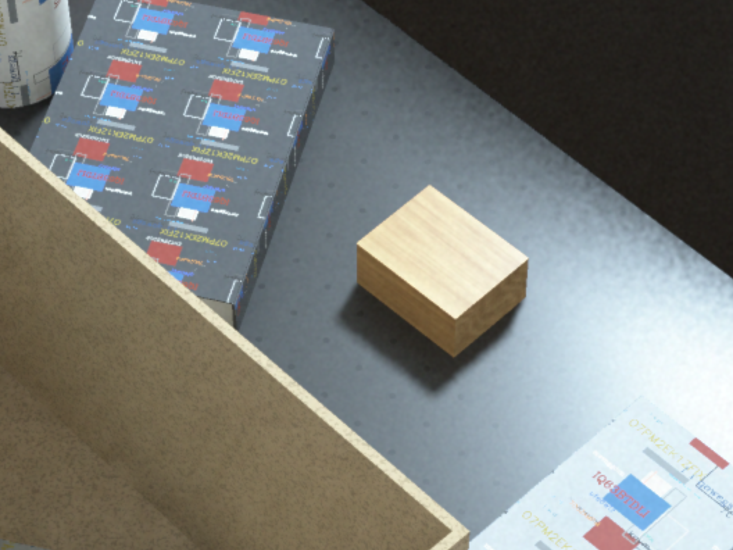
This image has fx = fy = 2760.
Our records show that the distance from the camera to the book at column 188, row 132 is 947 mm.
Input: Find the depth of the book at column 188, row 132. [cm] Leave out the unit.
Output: 94.7
